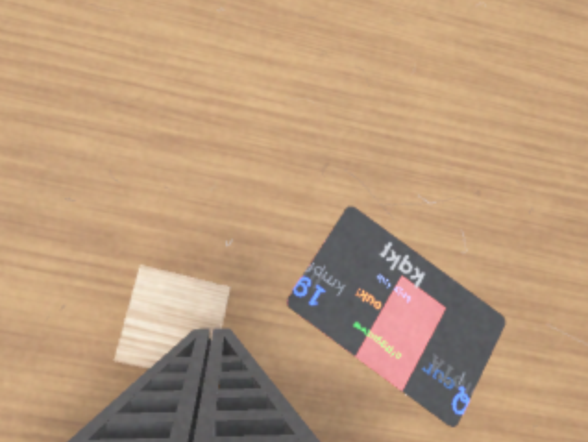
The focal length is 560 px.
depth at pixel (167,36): 24.7 cm
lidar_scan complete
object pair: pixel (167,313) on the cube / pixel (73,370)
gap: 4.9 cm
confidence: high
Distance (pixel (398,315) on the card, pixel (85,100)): 16 cm
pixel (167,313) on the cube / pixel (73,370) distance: 4.9 cm
